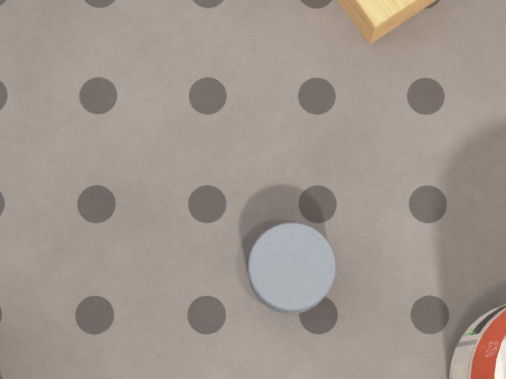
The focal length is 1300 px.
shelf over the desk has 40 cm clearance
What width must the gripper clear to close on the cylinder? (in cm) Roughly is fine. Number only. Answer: 4
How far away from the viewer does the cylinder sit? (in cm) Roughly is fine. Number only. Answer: 60
